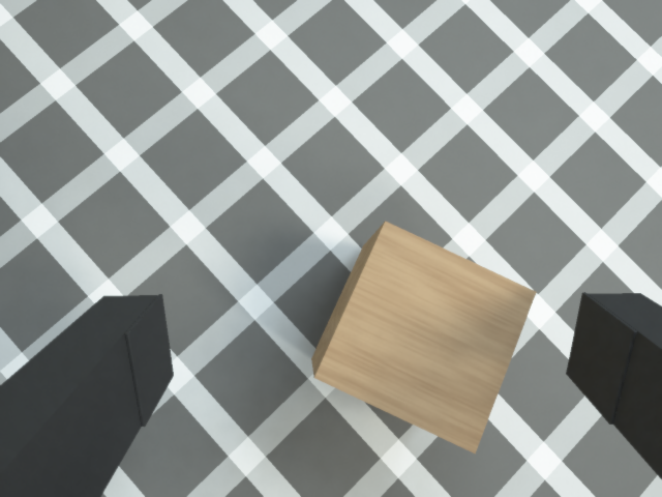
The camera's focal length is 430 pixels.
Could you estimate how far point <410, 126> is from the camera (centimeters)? 17
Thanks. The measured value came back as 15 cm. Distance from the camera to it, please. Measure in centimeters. 15
